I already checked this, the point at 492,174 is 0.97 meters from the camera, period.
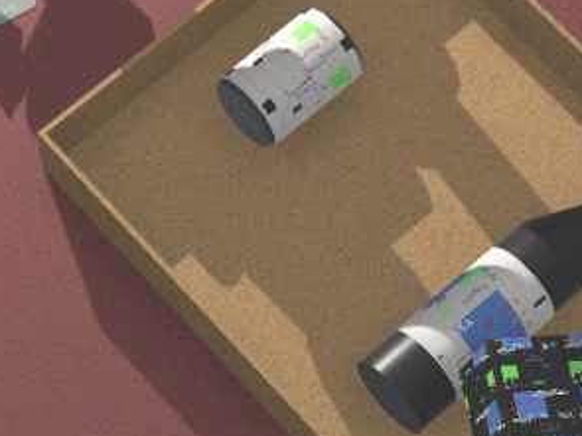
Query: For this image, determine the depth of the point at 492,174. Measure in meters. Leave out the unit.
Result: 0.97
